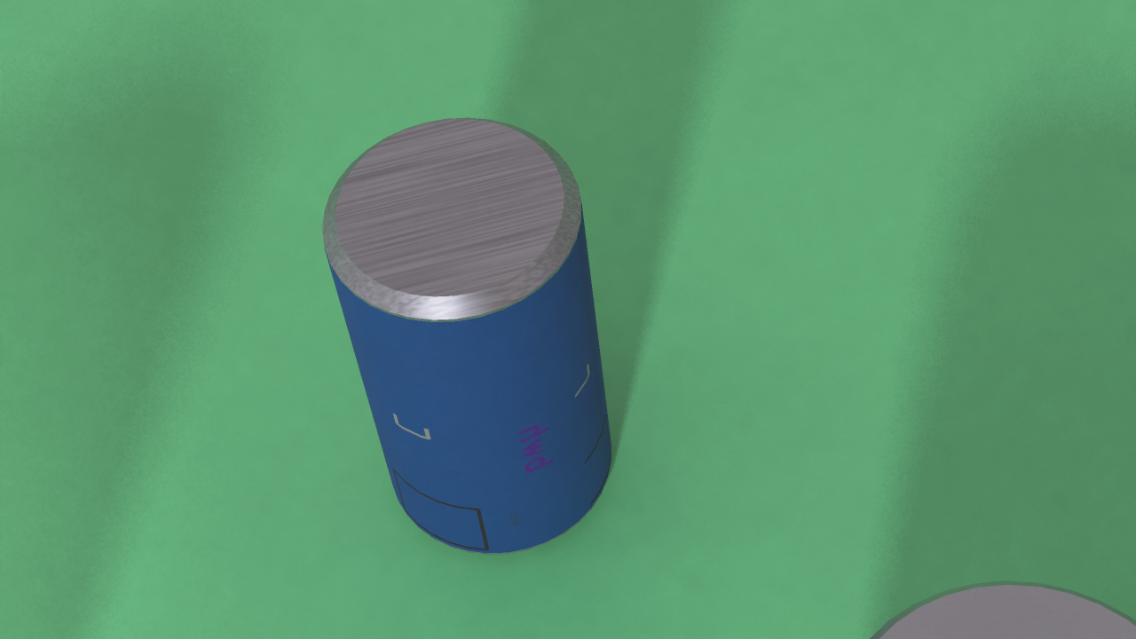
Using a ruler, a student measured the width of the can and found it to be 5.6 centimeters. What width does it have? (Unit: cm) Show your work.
Real size ≈ 5.6 cm, as given
There's nothing to calculate: the width is 5.6 cm.
